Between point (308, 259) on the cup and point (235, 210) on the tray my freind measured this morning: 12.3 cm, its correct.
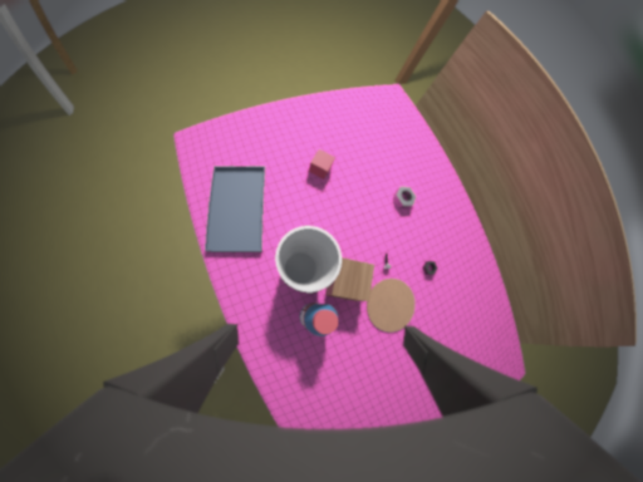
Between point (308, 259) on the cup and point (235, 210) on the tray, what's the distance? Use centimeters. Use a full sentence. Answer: The segment joining point (308, 259) on the cup and point (235, 210) on the tray has a length of 12.3 cm.
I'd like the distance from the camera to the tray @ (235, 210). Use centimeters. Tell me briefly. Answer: The camera is separated from the tray @ (235, 210) by 33.8 cm.
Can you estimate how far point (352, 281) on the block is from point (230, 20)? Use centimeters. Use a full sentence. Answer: The 3D distance between point (352, 281) on the block and point (230, 20) comes to 220.4 cm.
